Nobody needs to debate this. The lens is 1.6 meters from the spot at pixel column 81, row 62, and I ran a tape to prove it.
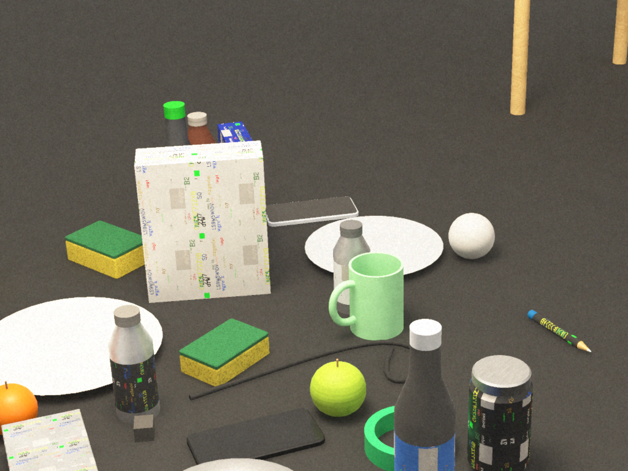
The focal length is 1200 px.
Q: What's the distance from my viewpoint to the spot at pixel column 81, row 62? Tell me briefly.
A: The spot at pixel column 81, row 62 has a depth from the camera of 1.6 meters.
